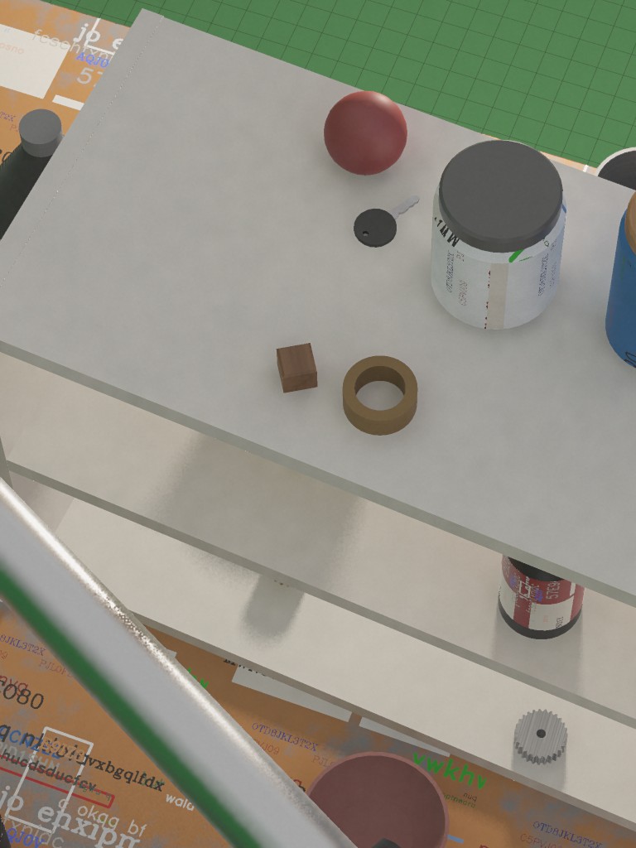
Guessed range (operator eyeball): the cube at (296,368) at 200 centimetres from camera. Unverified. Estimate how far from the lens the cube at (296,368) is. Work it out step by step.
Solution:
Physical size: about 2.3 cm
Edge pixels: (279, 371), (315, 364)
Size in pixels = sqrt((315 - 279)^2 + (371 - 364)^2) = 37 px
Focal length: about 2700 px
Distance from the camera = focal length * physical size / size in pixels = 2700 * 2.3 / 37 = 167.8 cm
